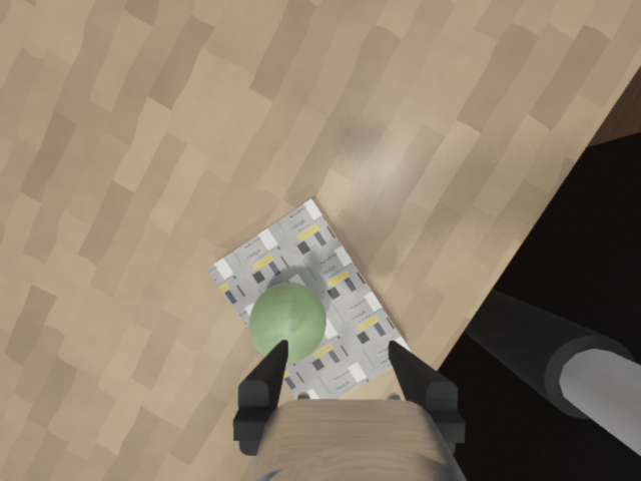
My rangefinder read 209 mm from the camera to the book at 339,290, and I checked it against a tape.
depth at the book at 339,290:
209 mm.
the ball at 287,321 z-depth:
153 mm.
